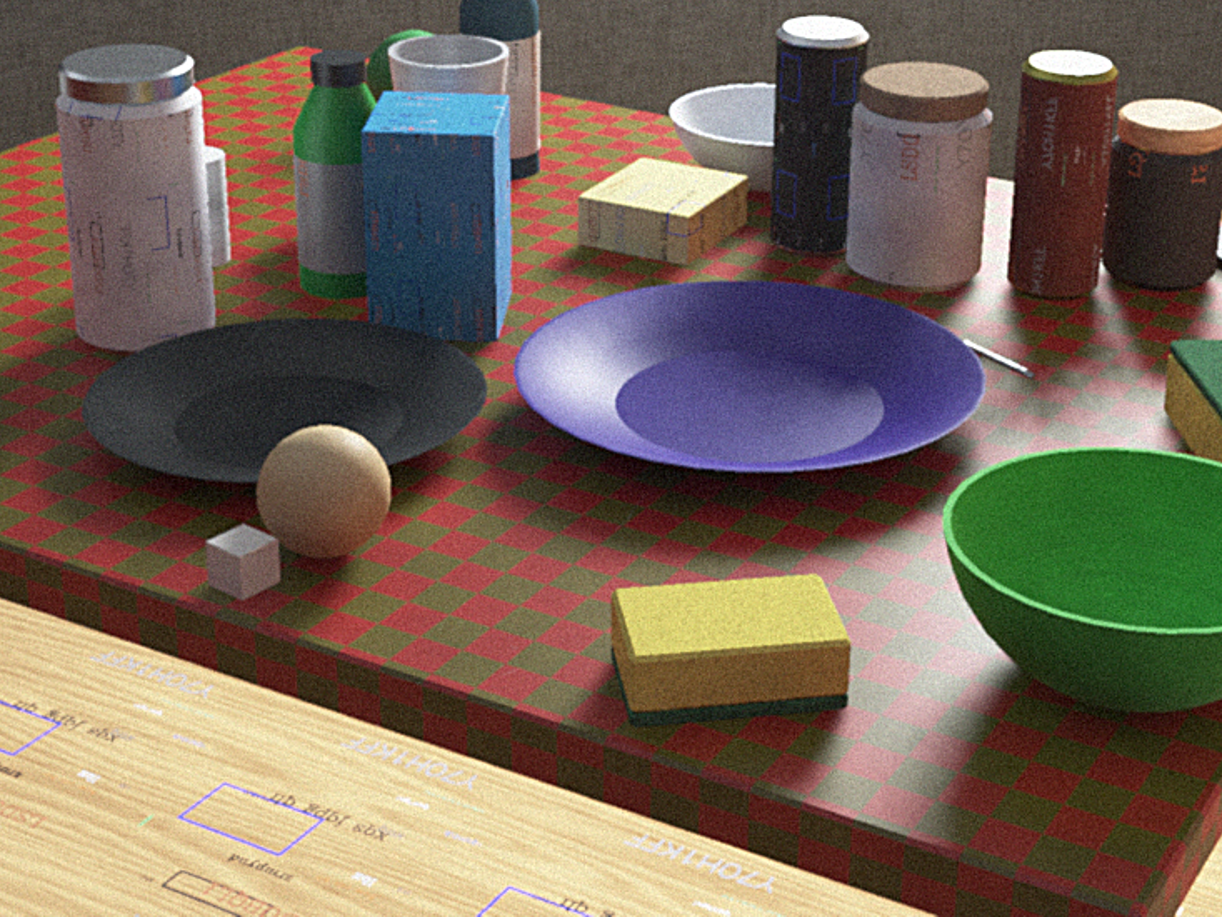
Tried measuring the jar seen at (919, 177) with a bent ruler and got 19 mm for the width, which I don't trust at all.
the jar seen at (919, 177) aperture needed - 77 mm
